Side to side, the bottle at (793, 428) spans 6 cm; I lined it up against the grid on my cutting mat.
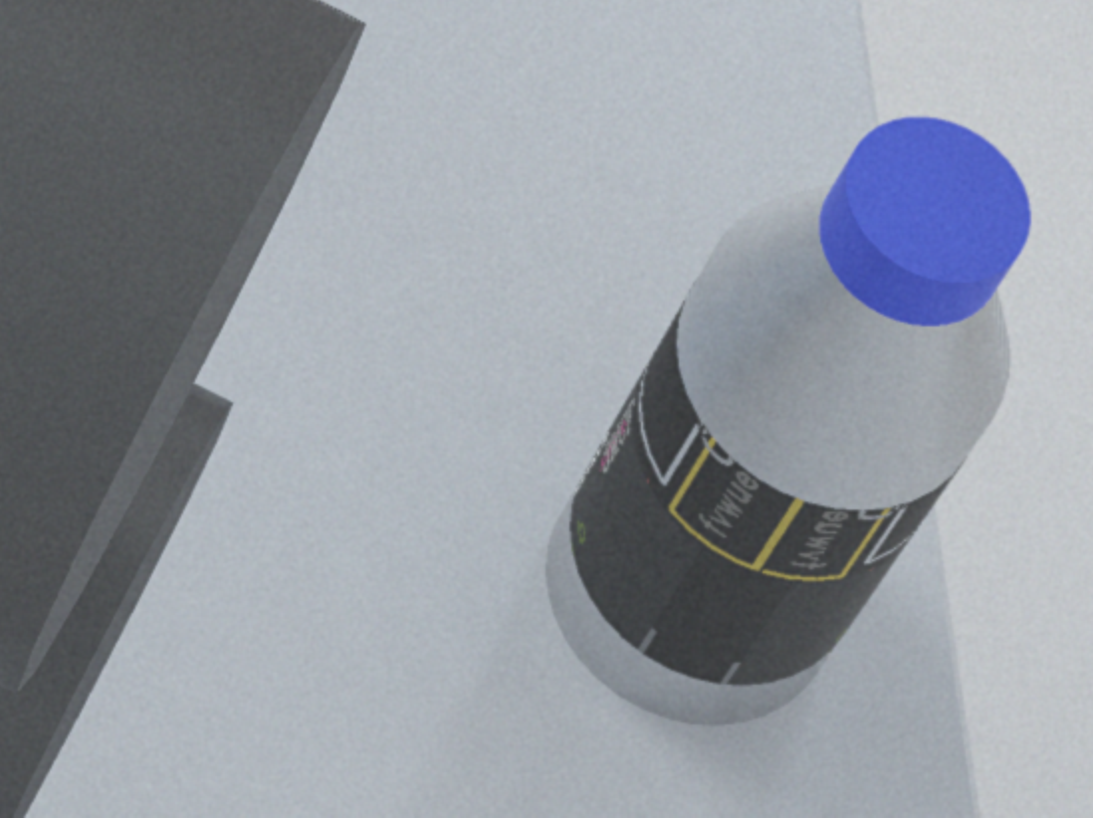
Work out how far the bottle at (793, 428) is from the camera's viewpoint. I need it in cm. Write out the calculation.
True span ≈ 6.0 cm (as stated)
Edge pixels: (664, 334), (938, 498)
Span in pixels = √((938 - 664)² + (498 - 334)²) = 319 px
Focal length ≈ 5380 px
Depth = focal length × true span / span in pixels = 5380 × 6.0 / 319 = 101.2 cm
